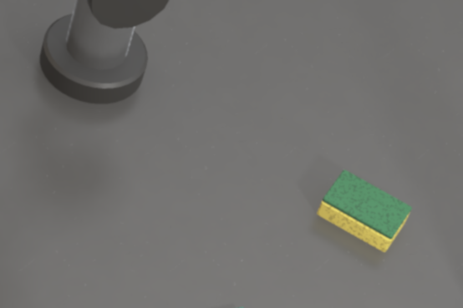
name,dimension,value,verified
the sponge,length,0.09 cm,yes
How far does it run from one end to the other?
I think there's been a mix-up: it looks like 0.09 metres, not 0.09 cm.
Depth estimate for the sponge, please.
About 2.17 metres.
